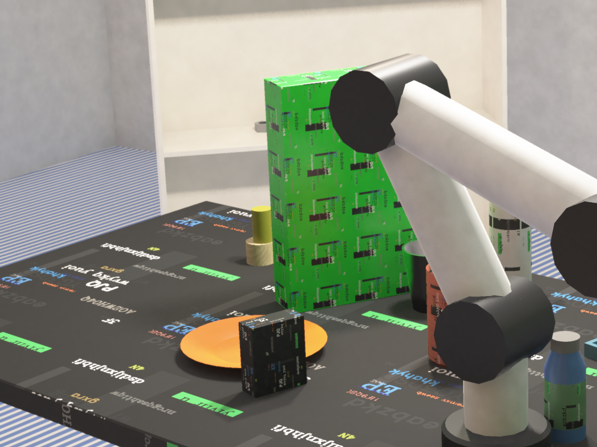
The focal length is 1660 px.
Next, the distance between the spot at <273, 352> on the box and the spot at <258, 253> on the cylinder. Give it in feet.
1.5 ft
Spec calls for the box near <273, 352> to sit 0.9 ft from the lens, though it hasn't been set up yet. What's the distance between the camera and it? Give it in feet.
6 ft
